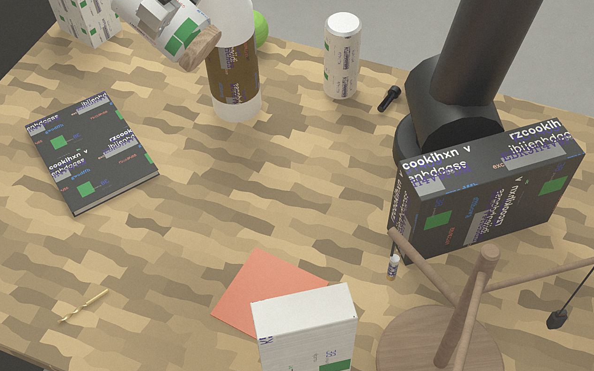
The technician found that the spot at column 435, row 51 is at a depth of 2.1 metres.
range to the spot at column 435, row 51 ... 2.1 metres
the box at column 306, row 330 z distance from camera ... 0.522 metres
